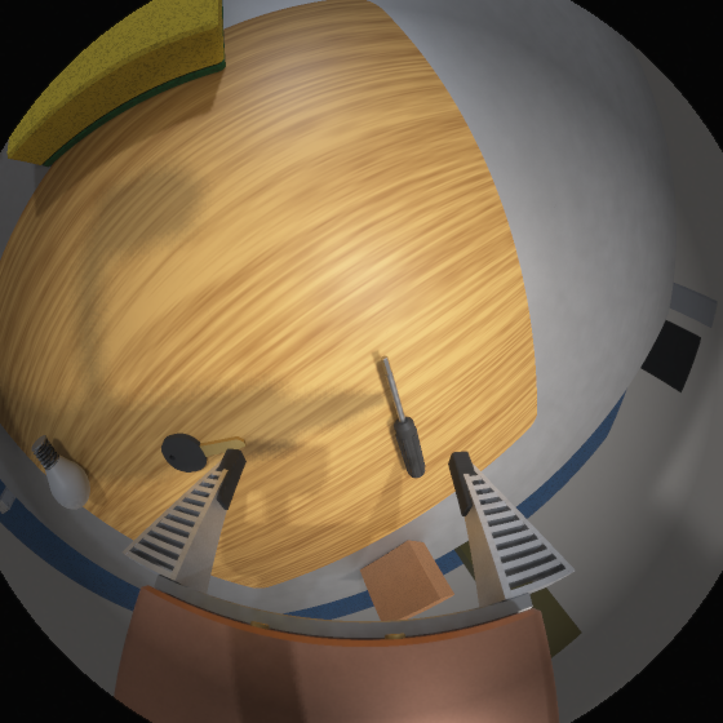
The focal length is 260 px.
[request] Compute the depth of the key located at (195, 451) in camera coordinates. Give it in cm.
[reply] 11.9 cm
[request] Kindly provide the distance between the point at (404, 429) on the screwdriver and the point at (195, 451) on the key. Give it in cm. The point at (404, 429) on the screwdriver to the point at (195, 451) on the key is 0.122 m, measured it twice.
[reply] 12.2 cm
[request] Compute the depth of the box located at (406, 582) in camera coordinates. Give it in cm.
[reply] 21.5 cm
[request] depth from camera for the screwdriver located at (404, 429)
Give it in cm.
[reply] 14.8 cm
